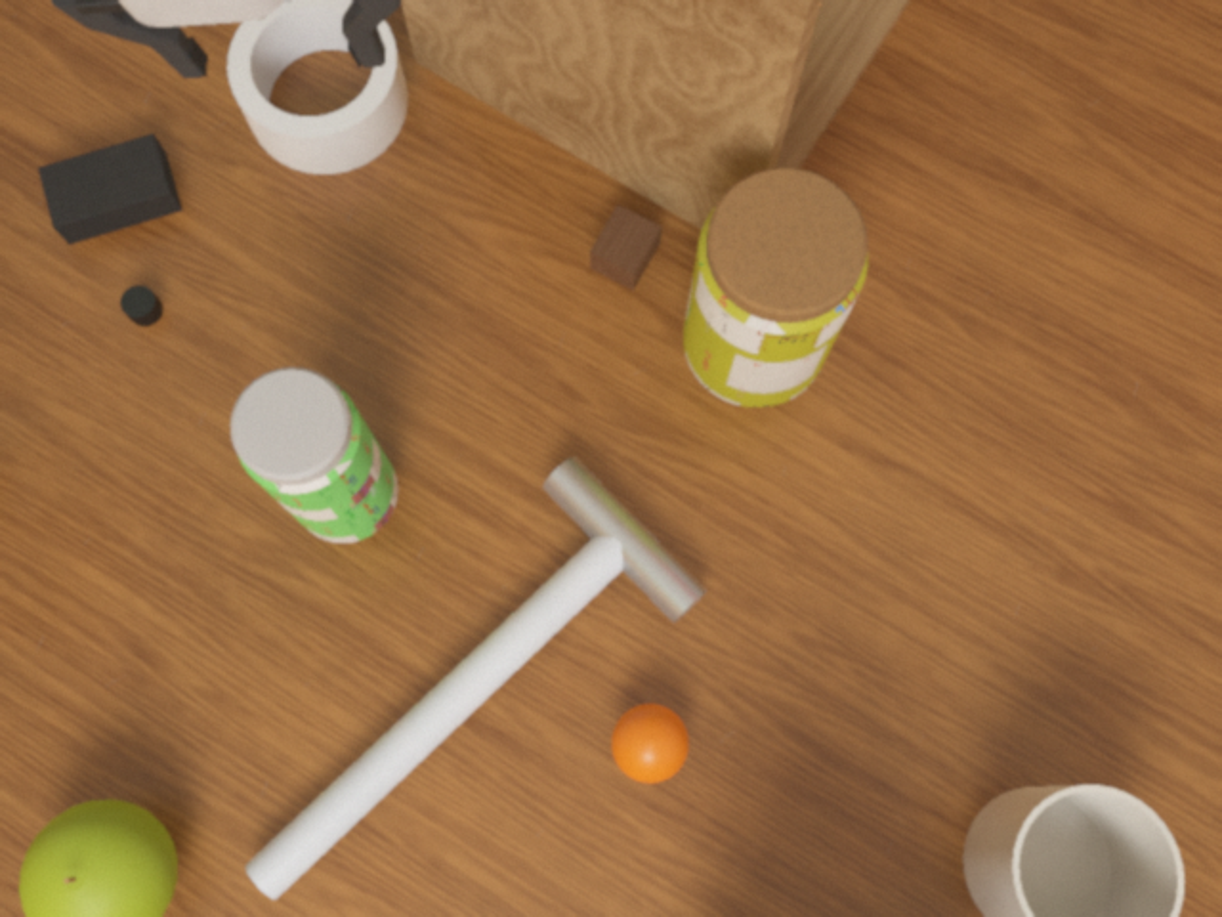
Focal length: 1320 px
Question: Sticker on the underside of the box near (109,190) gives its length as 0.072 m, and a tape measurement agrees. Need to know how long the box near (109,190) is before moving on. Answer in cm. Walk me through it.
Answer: Physical size ≈ 7.2 cm (given)
No estimate is needed, so the answer is 7.2 cm.
